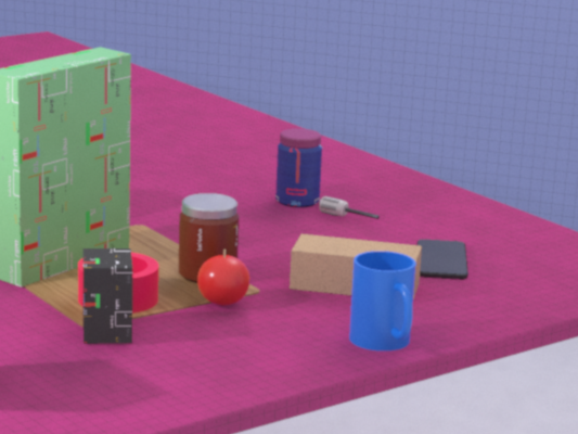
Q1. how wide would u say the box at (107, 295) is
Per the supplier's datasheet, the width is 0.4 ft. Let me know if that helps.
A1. 0.4 ft

